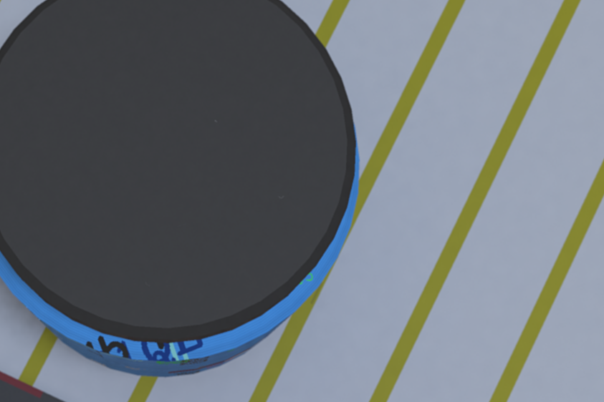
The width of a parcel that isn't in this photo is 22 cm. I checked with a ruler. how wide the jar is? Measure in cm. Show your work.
Depth ≈ 27.8 cm
Opposite edges: (21, 23), (304, 300)
Span in pixels = √((304 − 21)² + (300 − 23)²) = 396 px
Focal length ≈ 1400 px
Real span = depth × span in pixels / focal length = 27.8 × 396 / 1400 = 7.9 cm
